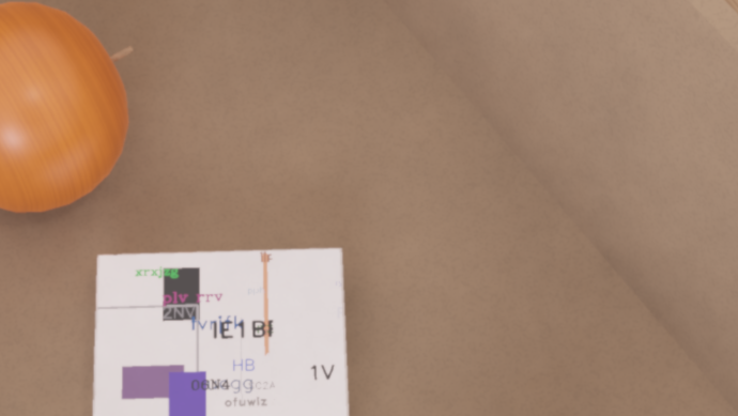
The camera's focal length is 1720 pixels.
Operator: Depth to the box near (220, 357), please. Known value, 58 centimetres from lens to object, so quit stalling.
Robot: 58 centimetres.
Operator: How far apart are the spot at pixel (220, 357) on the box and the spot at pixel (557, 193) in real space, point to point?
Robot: 14.4 centimetres.
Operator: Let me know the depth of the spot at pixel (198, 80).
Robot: 66.4 centimetres.
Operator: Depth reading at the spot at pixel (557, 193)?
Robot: 63.7 centimetres.
